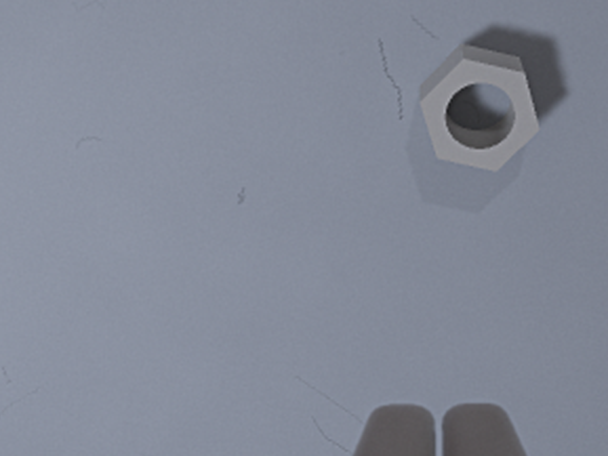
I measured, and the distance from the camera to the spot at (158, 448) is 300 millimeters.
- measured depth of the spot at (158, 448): 300 millimeters
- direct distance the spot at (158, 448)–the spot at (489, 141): 117 millimeters
